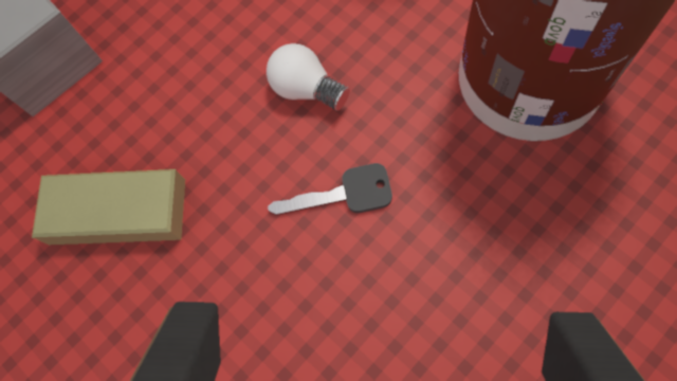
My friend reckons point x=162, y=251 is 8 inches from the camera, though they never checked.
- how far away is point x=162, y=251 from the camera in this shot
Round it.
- About 10 inches
